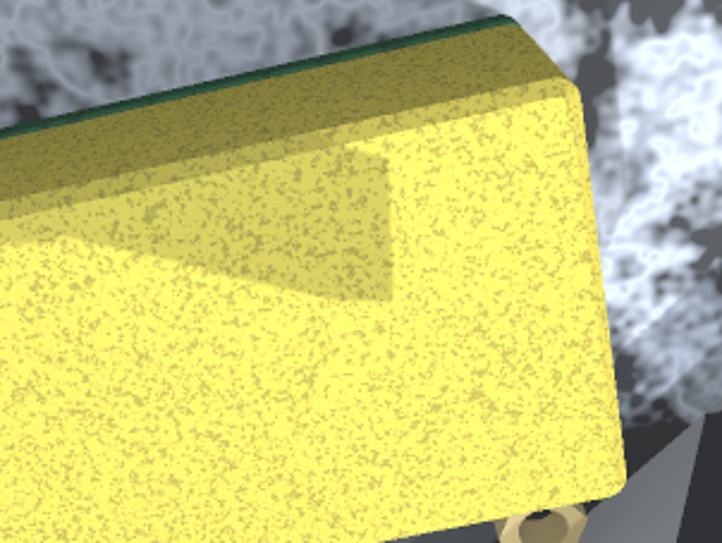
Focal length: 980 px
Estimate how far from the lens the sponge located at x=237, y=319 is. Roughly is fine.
14 cm

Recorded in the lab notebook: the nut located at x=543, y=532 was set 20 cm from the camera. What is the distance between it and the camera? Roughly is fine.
20 cm

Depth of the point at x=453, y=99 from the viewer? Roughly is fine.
12 cm

